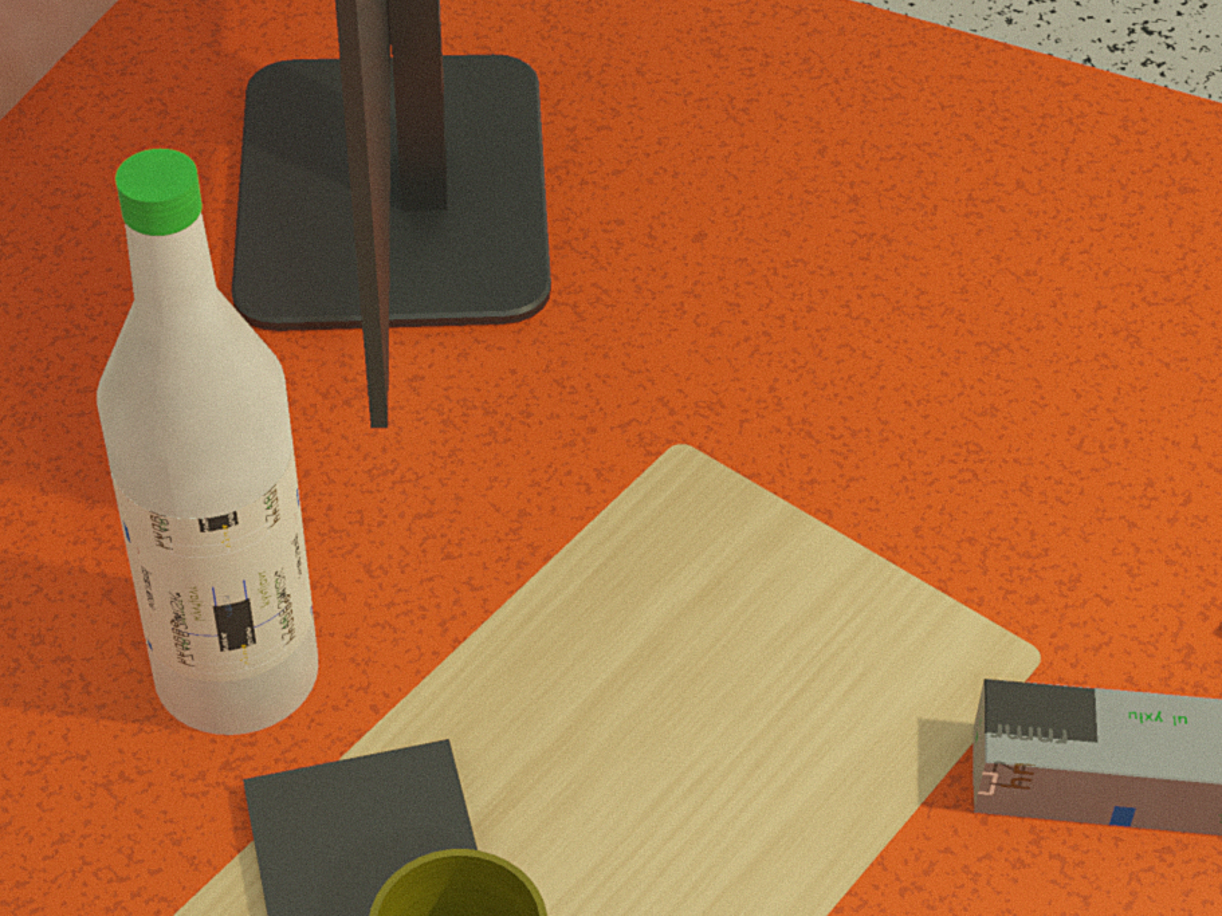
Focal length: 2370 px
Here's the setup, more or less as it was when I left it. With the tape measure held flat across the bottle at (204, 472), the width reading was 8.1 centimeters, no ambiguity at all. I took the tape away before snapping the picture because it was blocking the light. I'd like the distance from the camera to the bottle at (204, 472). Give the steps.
Physical size ≈ 8.1 cm (your figure)
Edge pixels: (109, 459), (288, 423)
Size in the image = √((288 - 109)² + (459 - 423)²) = 183 px
Distance = focal length × physical size / size in the image = 2370 × 8.1 / 183 = 104.9 cm
